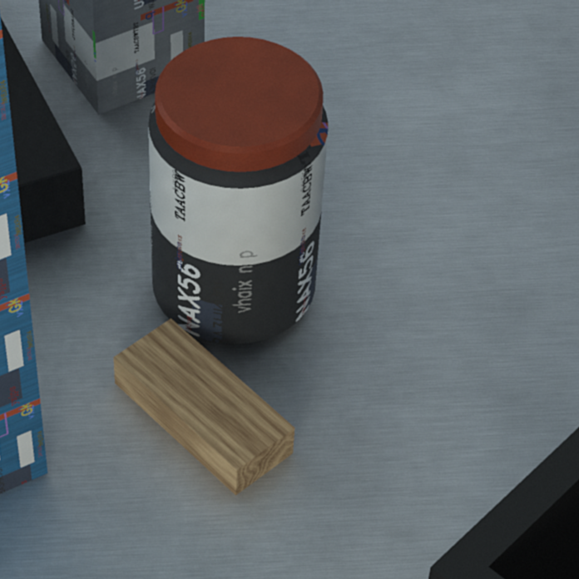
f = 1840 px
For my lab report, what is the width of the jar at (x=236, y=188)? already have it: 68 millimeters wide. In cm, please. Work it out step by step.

True size ≈ 6.8 cm (your figure)
Answer: 6.8 cm
